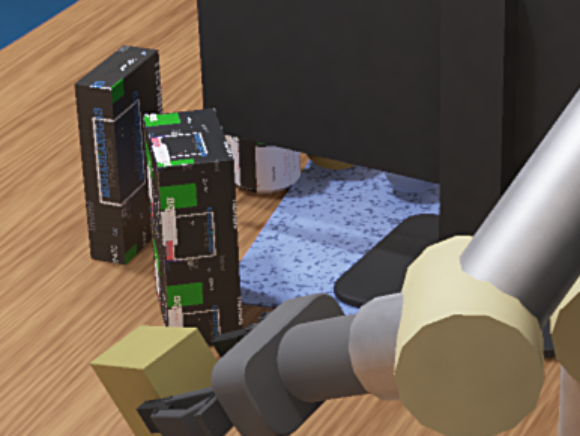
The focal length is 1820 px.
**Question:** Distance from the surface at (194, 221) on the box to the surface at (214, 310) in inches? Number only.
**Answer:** 3

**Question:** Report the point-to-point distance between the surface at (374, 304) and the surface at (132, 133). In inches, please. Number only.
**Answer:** 22

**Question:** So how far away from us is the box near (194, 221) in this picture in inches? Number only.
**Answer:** 57

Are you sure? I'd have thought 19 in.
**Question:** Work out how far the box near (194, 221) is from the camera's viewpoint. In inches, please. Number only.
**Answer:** 57

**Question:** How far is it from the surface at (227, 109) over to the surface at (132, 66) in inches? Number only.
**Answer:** 4

